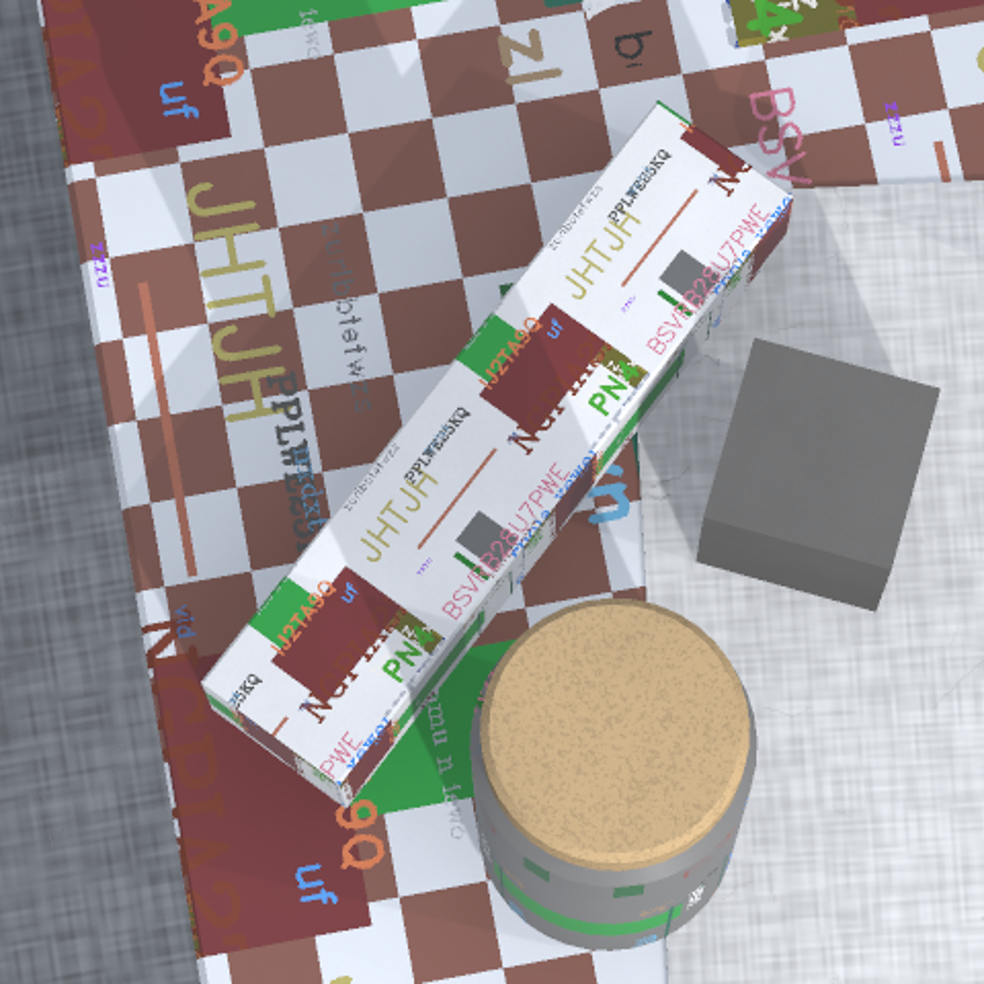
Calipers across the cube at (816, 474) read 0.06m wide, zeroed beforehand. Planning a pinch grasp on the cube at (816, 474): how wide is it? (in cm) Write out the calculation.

True size ≈ 6.0 cm, as given
No estimate is needed, so the answer is 6.0 cm.
